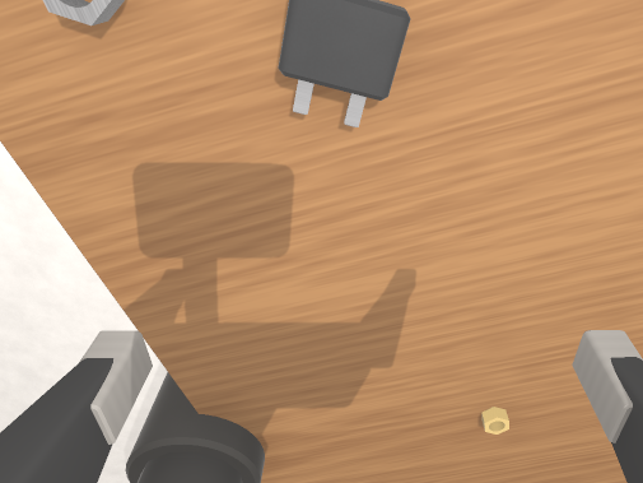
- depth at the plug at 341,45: 167 mm
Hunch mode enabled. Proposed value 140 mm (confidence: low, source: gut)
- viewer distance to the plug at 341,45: 167 mm
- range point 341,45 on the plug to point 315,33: 11 mm
